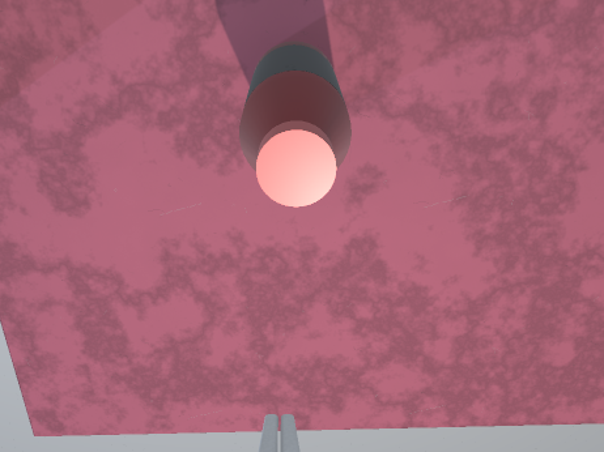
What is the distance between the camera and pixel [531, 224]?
Approximately 41.3 cm.

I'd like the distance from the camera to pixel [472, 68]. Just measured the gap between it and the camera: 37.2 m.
37.2 m can't be right. It looks like about 37.2 cm.

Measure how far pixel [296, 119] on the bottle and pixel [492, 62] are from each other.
Approximately 17.9 cm.

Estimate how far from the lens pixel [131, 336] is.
Approximately 44.4 cm.

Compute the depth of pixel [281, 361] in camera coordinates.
Approximately 45.6 cm.

